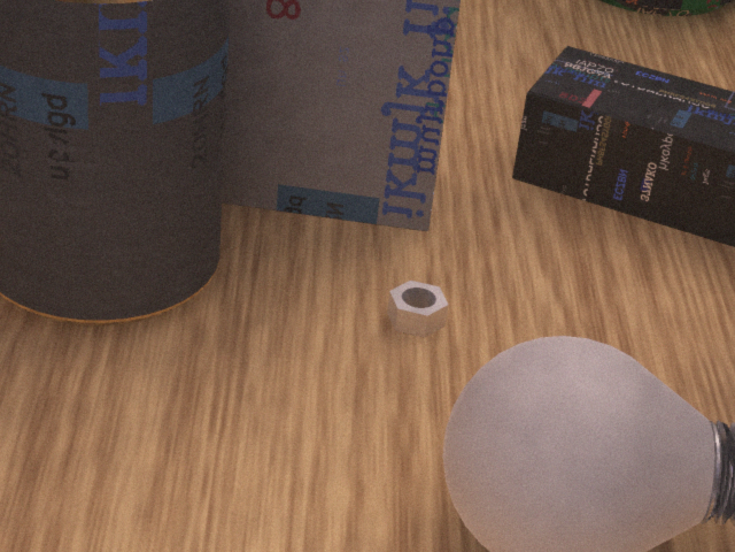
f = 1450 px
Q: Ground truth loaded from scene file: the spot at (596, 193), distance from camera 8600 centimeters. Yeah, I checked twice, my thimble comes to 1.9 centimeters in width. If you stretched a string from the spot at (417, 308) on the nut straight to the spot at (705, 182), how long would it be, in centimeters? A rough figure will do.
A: Around 12 centimeters, point to point.
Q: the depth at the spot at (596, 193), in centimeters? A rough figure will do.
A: I think there's been a mix-up: it looks like 51 centimeters, not 8600 centimeters.
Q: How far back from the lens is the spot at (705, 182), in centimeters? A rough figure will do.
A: About 49 centimeters from the camera.
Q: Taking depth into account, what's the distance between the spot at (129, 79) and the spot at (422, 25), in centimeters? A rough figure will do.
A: Roughly 11 centimeters in a straight line.
